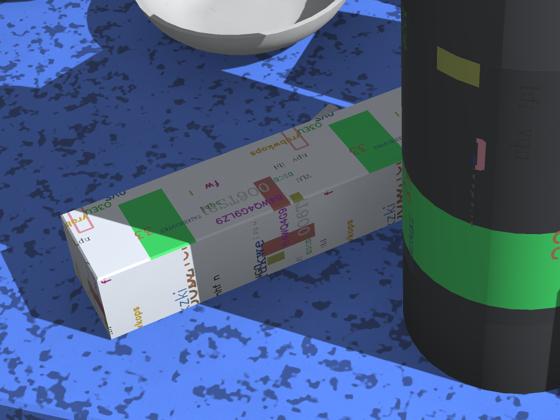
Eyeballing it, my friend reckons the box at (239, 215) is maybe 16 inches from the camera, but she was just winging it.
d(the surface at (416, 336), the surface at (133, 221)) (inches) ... 4.9
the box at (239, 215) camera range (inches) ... 20.2
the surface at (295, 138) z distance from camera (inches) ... 21.5
